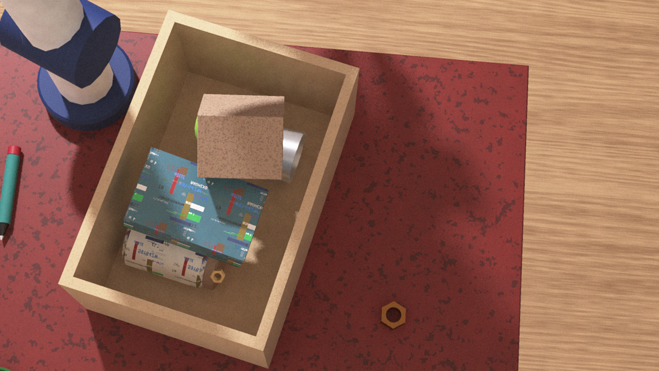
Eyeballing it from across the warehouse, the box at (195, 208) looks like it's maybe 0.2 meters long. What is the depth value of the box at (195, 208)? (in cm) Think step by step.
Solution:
Physical size ≈ 15.7 cm
Edges: (136, 186), (255, 229)
Apparent size = √((255 − 136)² + (229 − 186)²) = 127 px
Focal length ≈ 1080 px
Depth = focal length × physical size / apparent size = 1080 × 15.7 / 127 = 133.5 cm
